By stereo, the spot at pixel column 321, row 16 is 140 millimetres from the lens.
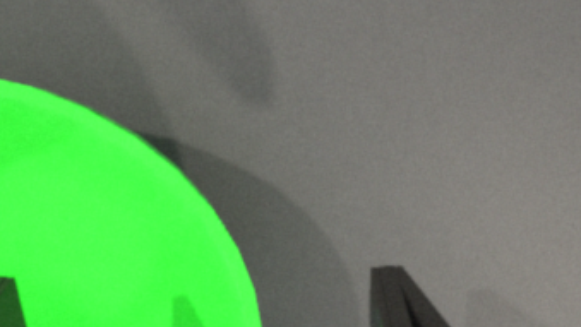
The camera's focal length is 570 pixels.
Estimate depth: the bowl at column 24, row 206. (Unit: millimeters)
162 millimetres.

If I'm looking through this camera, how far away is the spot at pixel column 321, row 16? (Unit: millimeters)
140 millimetres.

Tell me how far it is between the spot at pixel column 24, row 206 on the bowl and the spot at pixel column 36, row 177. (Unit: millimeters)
10 millimetres.

